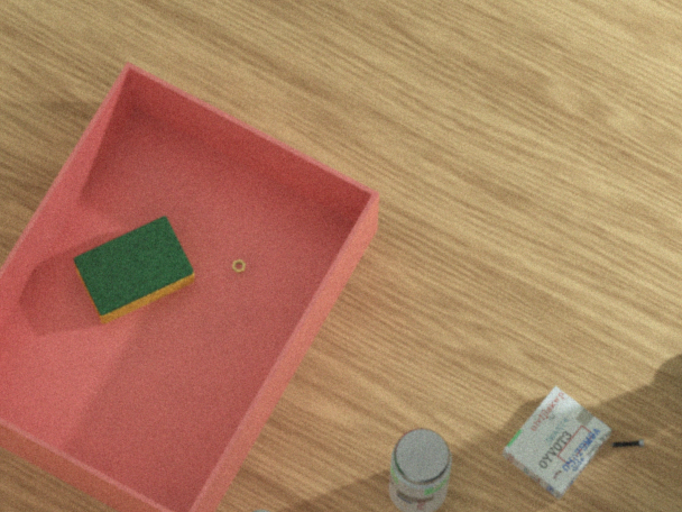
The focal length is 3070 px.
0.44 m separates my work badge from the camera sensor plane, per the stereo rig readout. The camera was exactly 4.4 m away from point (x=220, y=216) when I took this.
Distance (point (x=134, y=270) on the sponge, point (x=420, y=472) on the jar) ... 0.53 m.
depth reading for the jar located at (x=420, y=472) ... 4.09 m.
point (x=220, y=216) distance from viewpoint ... 4.4 m.
